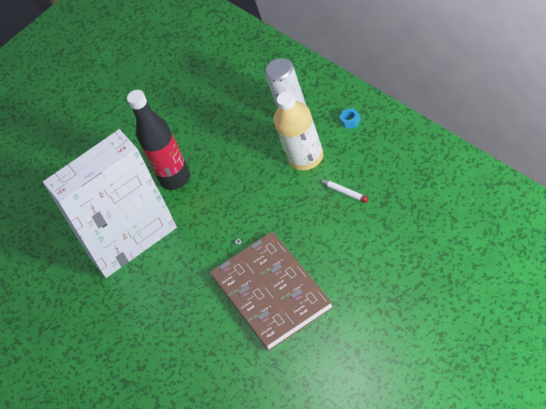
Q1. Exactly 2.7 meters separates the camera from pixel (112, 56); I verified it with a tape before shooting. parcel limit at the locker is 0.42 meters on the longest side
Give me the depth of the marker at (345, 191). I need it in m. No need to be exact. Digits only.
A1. 2.3

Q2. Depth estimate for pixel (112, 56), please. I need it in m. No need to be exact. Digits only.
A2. 2.7

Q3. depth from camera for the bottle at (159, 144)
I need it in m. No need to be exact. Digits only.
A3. 2.3

